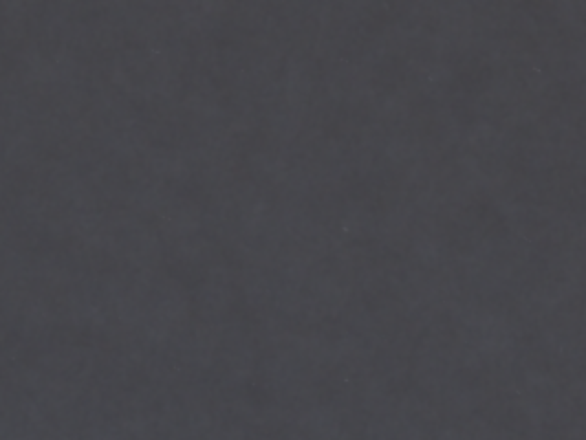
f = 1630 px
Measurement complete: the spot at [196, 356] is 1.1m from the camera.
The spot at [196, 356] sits 1.1m from the camera.
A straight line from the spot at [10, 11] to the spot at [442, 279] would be 0.316m long.
